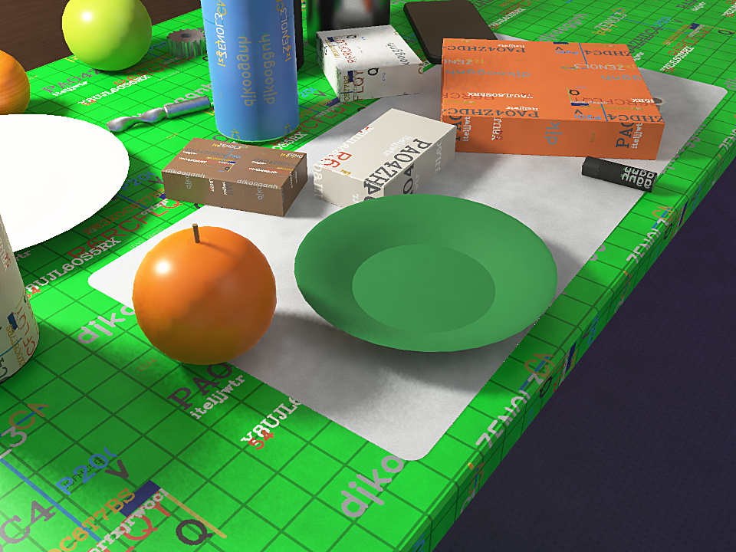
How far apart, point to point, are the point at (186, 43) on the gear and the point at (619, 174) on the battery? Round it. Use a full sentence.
The segment joining the point at (186, 43) on the gear and the point at (619, 174) on the battery has a length of 42 cm.
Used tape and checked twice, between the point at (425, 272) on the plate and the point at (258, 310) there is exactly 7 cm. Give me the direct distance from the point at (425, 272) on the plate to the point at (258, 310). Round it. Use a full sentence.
The vector from the point at (425, 272) on the plate to the point at (258, 310) has a length of 7 cm.
